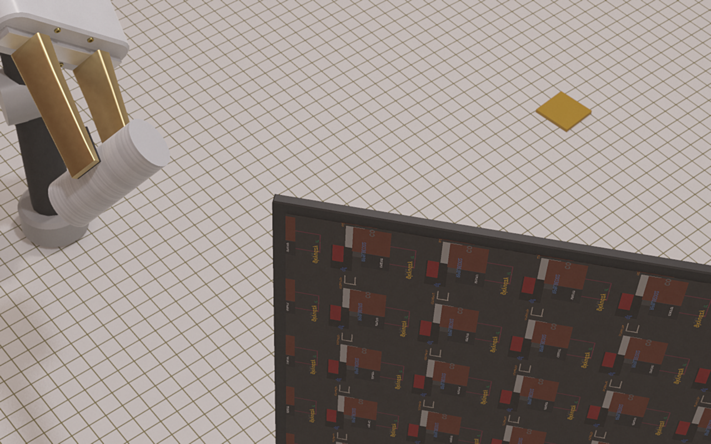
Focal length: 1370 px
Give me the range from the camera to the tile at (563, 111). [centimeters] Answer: 156.2 cm.
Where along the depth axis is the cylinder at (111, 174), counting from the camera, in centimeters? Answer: 93.3 cm.
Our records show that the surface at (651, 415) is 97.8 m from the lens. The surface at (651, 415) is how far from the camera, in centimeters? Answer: 97.8 m can't be right. It looks like about 97.8 cm.
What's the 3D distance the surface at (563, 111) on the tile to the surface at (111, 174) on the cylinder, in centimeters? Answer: 75.2 cm.
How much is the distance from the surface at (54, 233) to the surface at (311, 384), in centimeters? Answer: 46.1 cm.
